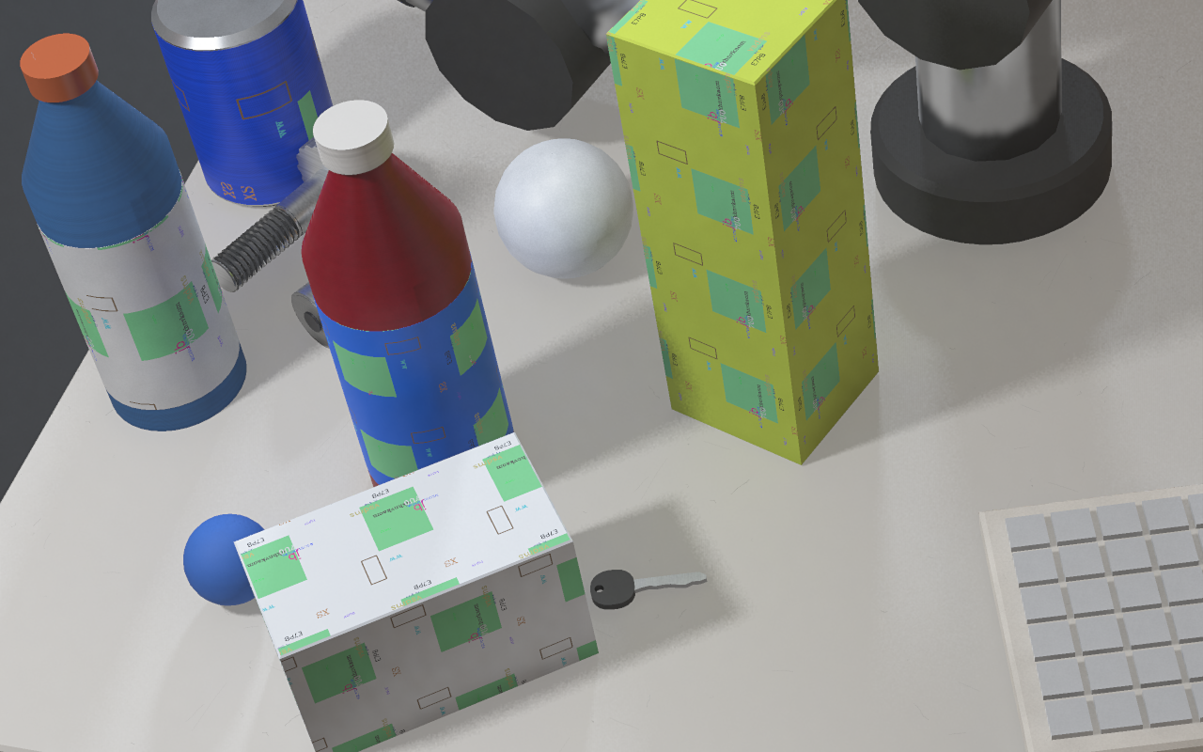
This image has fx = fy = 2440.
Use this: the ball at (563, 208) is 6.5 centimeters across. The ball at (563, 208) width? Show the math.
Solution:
Physical span ≈ 6.5 cm (as stated)
So the width is 6.5 cm.
